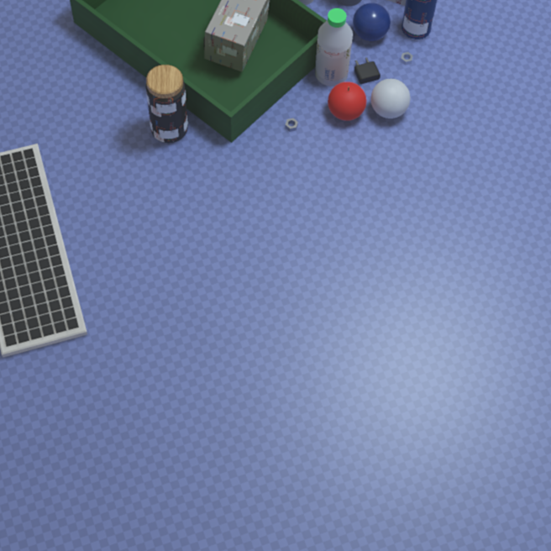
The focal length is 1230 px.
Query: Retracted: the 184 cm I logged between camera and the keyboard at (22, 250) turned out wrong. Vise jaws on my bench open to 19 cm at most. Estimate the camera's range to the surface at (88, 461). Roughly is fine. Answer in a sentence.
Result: The depth is 180 cm.
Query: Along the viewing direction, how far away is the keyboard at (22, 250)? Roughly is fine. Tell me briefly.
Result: Depth: 194 cm.
